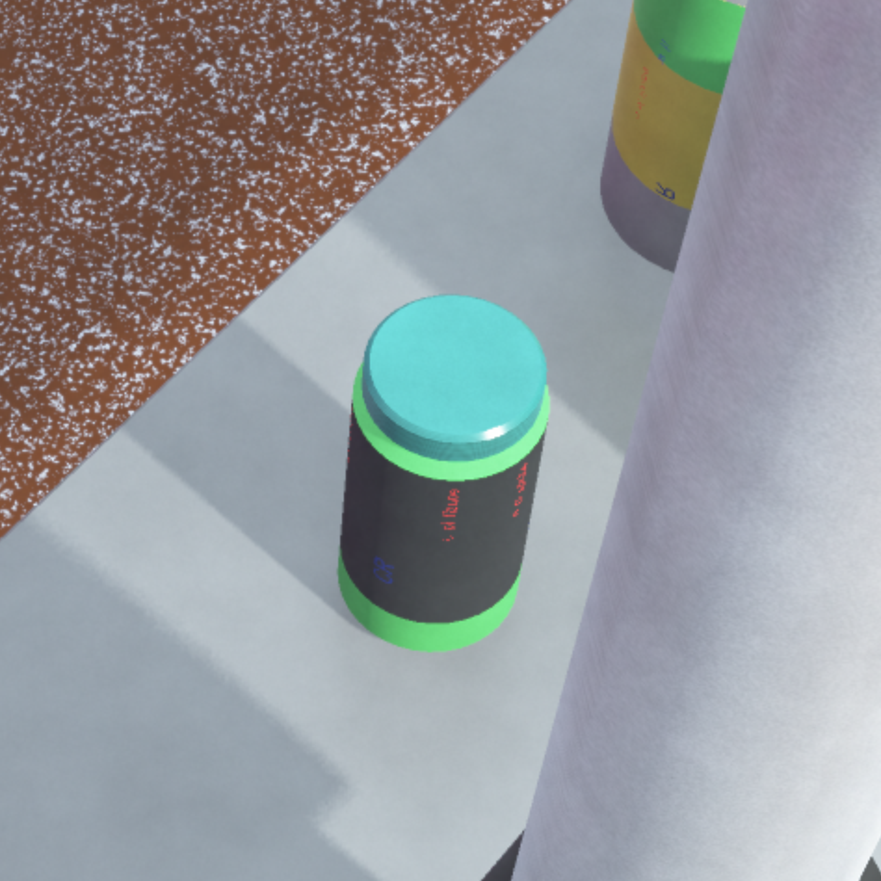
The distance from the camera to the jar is 1013 millimetres.
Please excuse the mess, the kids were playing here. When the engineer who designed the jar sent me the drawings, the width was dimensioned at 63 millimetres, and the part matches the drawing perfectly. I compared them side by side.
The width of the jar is 63 millimetres.
